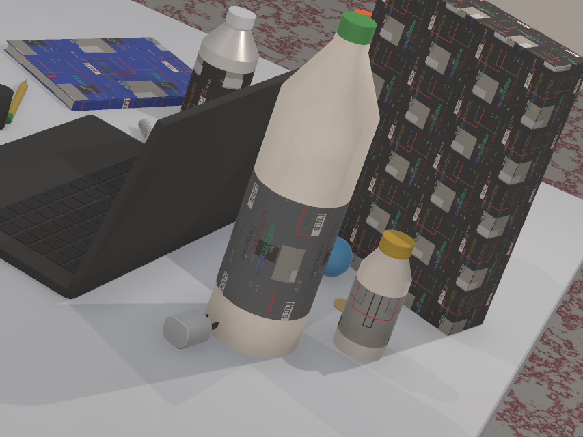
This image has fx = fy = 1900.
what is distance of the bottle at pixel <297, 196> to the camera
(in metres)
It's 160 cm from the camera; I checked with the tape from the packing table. 1.6 metres
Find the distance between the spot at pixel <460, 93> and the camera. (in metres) about 1.76 metres
